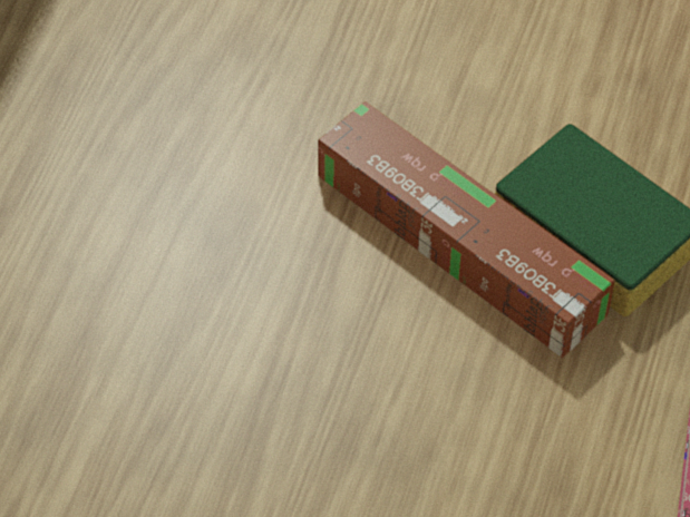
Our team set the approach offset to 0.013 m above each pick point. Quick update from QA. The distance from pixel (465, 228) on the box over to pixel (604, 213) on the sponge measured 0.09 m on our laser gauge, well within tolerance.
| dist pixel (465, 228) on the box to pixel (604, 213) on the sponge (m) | 0.09 |
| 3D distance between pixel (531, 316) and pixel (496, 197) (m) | 0.08 |
